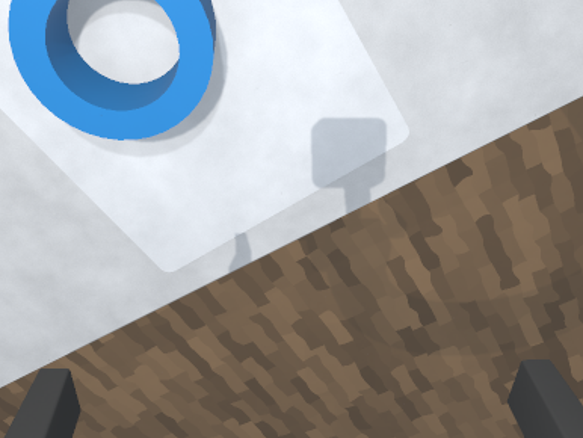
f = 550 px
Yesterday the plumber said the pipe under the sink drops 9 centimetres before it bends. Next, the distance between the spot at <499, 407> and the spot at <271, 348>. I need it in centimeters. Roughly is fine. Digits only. 86
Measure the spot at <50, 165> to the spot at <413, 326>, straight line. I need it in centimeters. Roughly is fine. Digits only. 144
